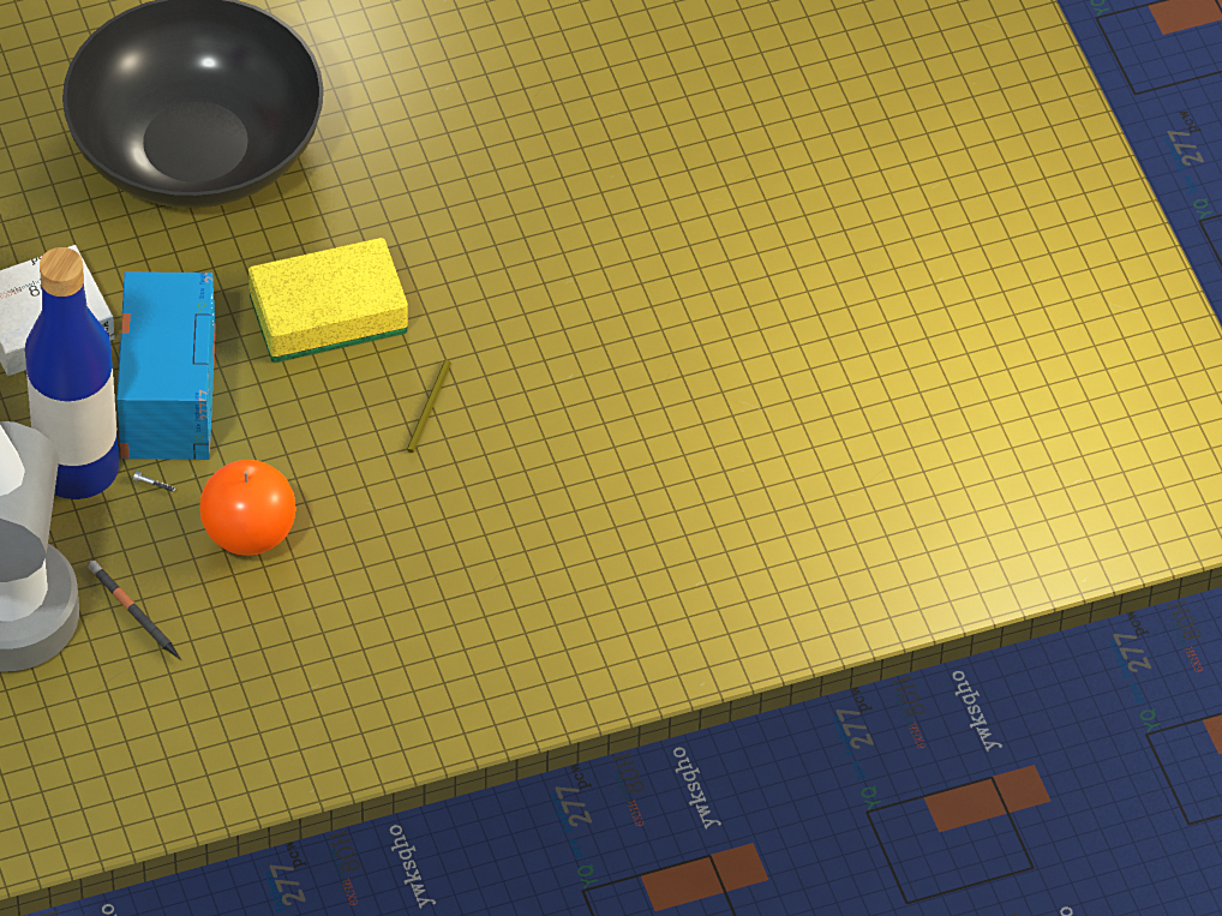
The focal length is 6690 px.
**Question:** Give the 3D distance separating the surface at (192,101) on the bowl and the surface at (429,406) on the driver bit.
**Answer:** That's roughly 0.34 m.

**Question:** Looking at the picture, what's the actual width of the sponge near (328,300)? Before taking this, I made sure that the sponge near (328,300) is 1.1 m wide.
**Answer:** It looks closer to 0.07 m, so I'd double-check that 1.1 m.

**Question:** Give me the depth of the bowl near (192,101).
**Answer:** Around 4.97 m.

